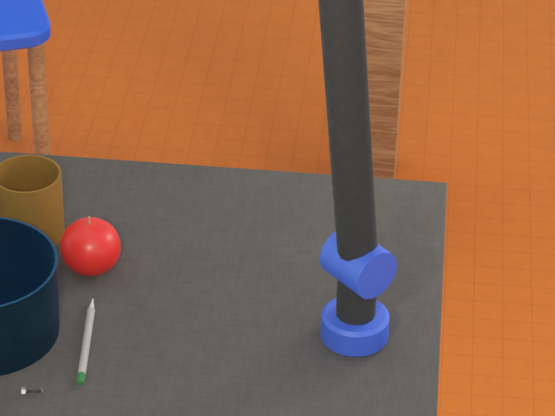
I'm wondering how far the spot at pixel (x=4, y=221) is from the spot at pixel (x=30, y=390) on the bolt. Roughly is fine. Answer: 0.2 m
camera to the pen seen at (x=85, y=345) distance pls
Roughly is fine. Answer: 2.1 m
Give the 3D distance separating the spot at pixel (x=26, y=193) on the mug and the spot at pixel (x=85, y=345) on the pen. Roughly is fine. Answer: 0.2 m
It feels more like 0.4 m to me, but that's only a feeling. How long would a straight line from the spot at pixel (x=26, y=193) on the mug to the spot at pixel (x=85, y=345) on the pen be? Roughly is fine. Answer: 0.2 m
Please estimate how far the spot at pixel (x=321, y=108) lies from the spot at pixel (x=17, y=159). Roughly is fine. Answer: 1.7 m
